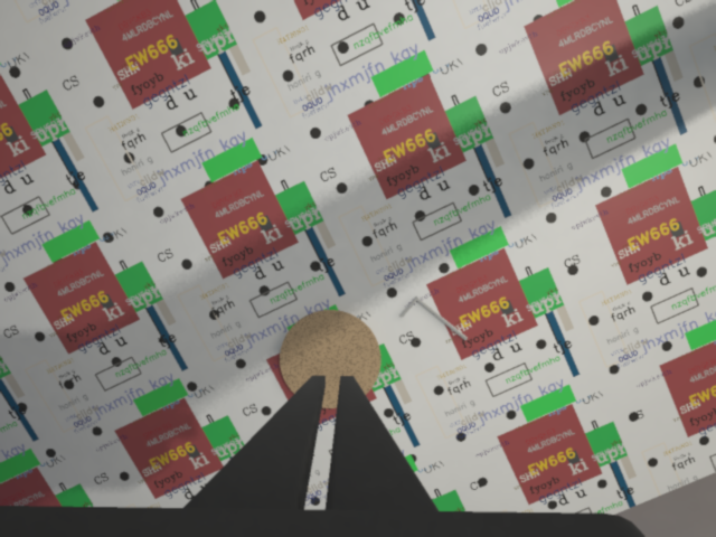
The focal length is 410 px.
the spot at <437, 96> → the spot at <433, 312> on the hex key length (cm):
18
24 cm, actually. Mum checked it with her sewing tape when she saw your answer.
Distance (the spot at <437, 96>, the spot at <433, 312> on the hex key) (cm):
24
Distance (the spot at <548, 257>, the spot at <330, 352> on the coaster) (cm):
27
